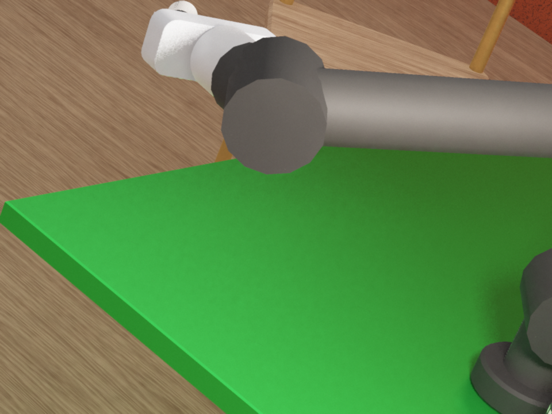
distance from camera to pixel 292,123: 1.77 m
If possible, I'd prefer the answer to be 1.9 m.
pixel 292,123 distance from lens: 1.77 m
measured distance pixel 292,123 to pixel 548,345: 0.5 m
